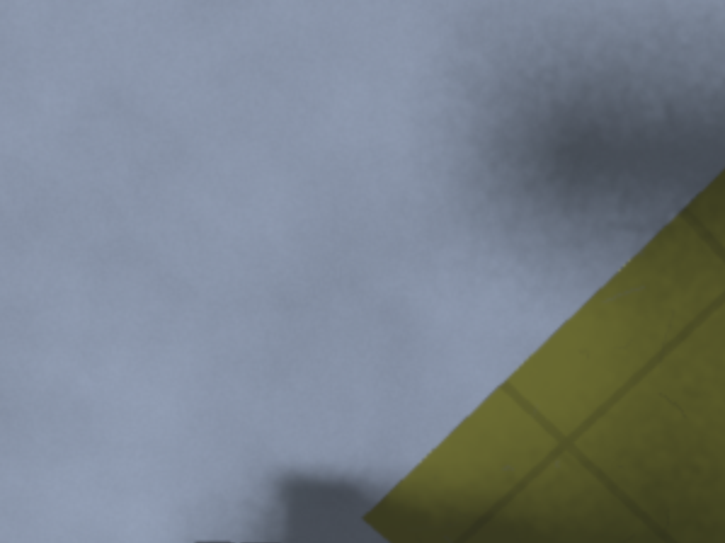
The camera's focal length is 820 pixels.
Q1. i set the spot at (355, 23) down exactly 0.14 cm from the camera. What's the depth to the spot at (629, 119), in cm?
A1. It's about 18.6 cm away.

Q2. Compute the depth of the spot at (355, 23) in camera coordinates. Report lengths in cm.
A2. Roughly 17.7 cm. The 0.14 cm figure must have the wrong number or unit.

